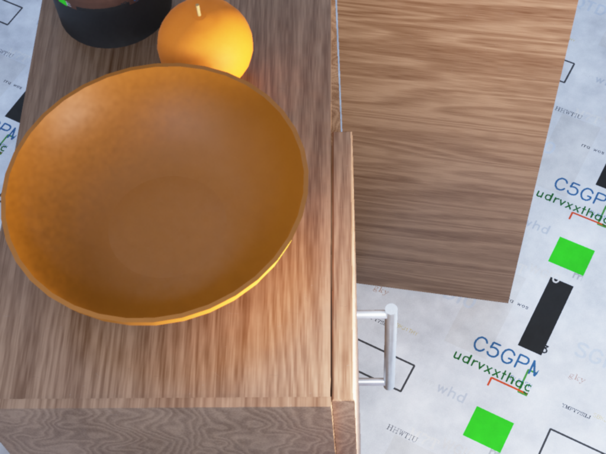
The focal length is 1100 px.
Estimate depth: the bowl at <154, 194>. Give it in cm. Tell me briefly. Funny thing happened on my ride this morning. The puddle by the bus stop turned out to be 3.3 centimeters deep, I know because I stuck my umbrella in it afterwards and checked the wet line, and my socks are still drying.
75.2 cm.
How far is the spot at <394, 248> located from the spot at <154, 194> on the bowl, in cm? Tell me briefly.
That's roughly 60 cm.
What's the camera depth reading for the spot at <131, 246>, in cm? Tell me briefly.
73.1 cm from the camera.
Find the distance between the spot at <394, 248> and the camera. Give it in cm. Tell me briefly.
Around 131.2 cm.
